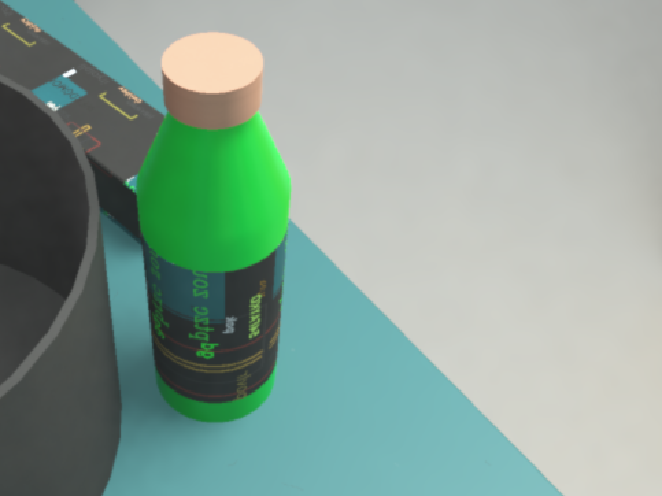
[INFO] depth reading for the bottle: 0.276 m
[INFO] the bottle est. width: 0.049 m
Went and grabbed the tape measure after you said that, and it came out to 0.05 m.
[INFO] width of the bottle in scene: 0.05 m
